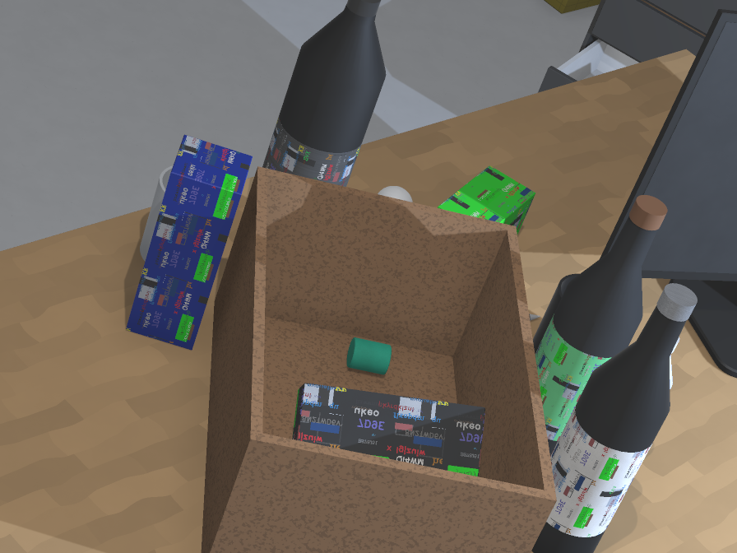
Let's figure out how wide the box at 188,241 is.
approx. 0.2 ft
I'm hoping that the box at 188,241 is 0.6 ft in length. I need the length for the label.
approx. 0.7 ft
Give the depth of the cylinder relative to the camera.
approx. 6.1 ft
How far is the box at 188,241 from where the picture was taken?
approx. 5.8 ft
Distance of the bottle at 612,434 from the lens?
approx. 5.5 ft
